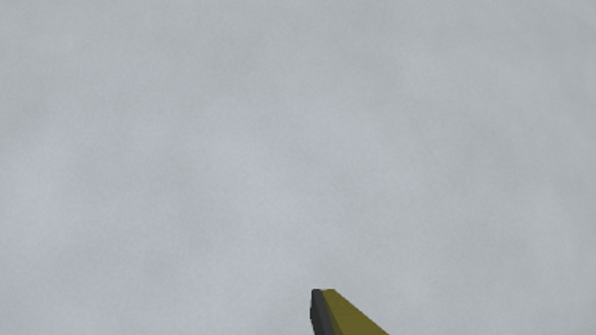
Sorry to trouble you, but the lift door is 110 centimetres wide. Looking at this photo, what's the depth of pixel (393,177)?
The depth at pixel (393,177) is 12 centimetres.
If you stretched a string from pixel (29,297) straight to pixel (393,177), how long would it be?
A string stretched from pixel (29,297) to pixel (393,177) would measure 10 centimetres.
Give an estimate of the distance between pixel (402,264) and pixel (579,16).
As the crow flies, pixel (402,264) to pixel (579,16) is 13 centimetres.
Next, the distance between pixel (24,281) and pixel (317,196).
The segment joining pixel (24,281) and pixel (317,196) has a length of 8 centimetres.
